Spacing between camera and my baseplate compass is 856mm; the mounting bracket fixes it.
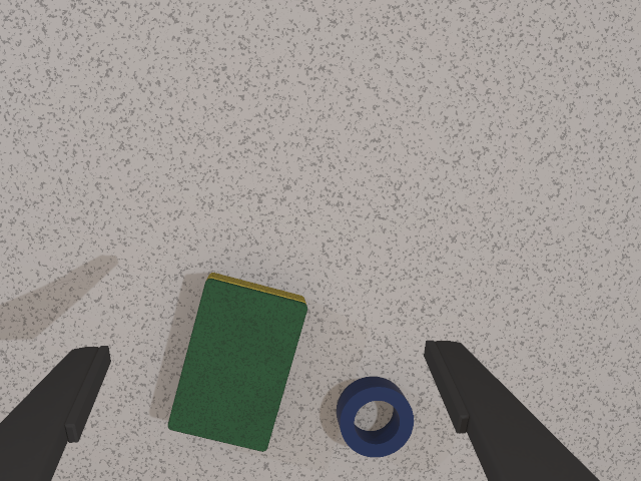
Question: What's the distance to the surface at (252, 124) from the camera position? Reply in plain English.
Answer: 354mm, roughly.

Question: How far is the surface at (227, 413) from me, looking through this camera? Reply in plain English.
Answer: It's about 351mm away.

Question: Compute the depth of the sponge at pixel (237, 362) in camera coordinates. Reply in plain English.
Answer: Around 347mm.

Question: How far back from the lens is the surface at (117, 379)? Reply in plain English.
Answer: It's roughly 366mm from the lens.

